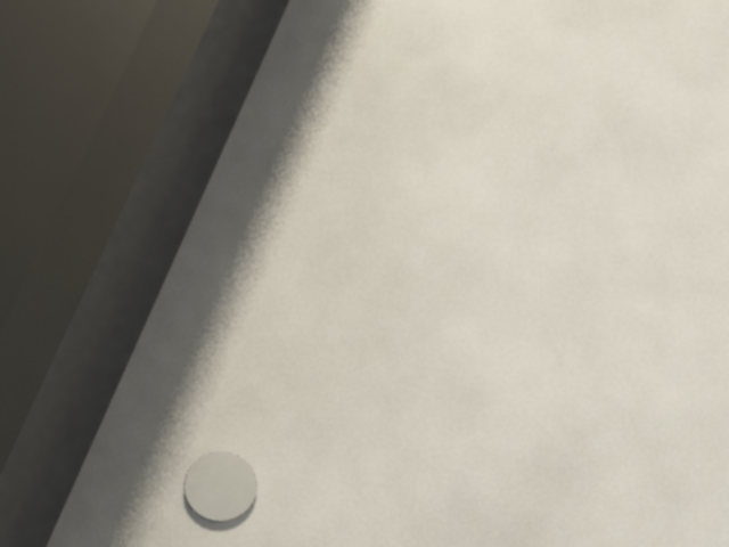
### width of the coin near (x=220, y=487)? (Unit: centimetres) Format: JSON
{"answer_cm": 1.8}

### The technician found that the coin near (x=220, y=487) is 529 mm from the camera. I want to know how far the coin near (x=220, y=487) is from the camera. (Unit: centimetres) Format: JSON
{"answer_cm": 52.9}

